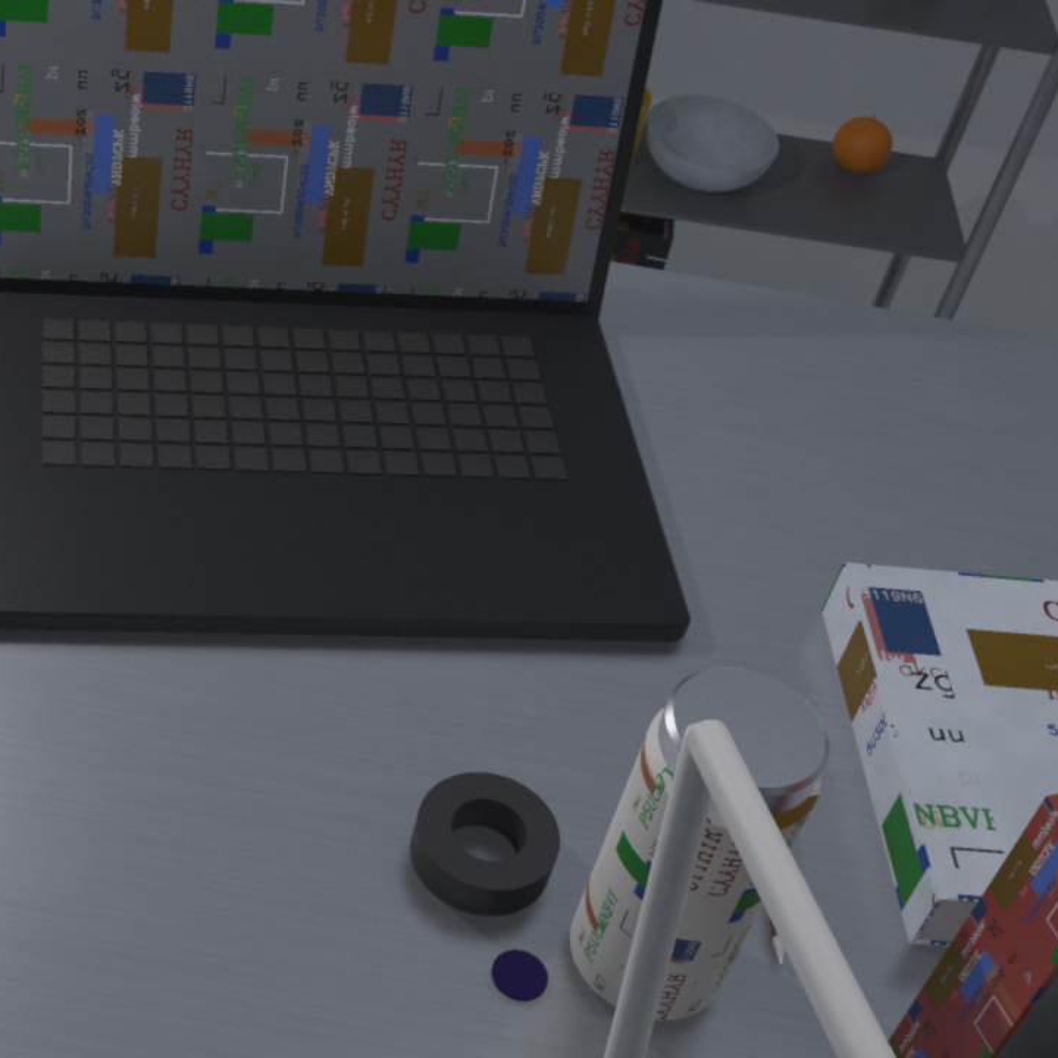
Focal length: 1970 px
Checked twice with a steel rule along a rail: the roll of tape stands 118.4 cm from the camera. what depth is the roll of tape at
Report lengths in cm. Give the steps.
Depth ~ 118.4 cm (as stated)
So the depth is 118.4 cm.
